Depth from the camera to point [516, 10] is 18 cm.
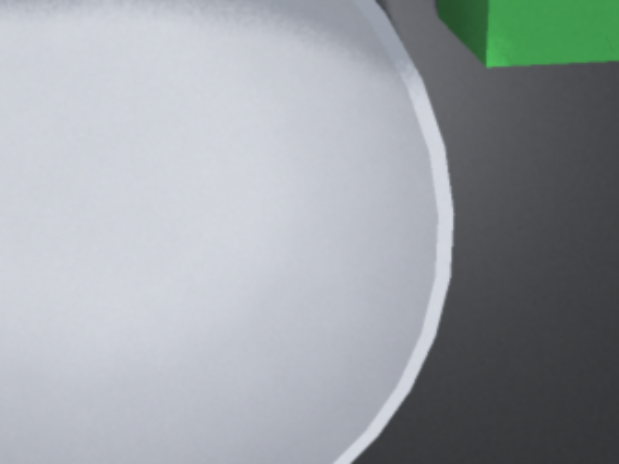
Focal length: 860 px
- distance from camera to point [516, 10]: 18 cm
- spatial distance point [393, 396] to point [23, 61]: 13.2 cm
